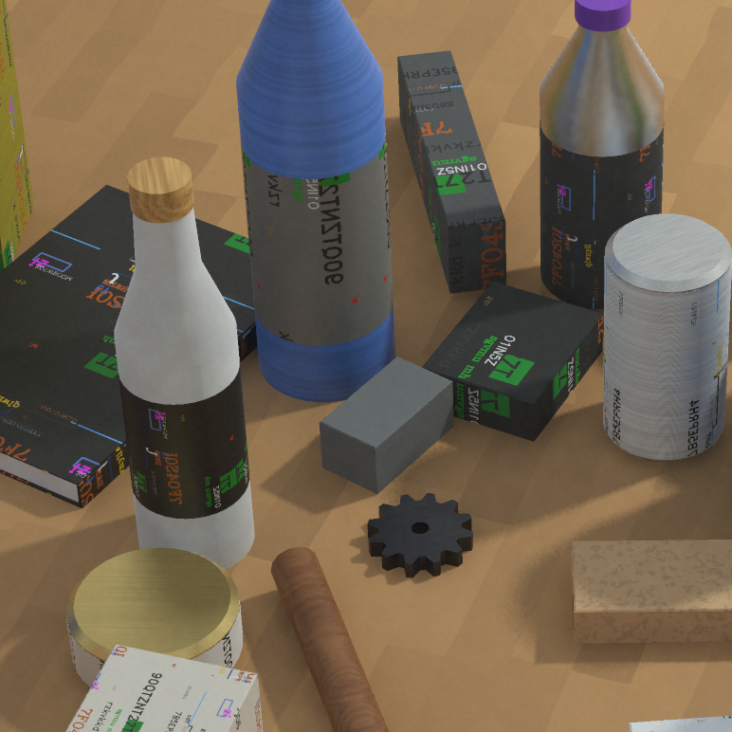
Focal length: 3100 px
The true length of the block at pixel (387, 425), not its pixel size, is 0.08 metres.
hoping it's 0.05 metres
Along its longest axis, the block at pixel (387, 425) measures 0.08 metres.
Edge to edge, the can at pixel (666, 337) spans 0.06 metres.
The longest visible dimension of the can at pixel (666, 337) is 0.13 metres.
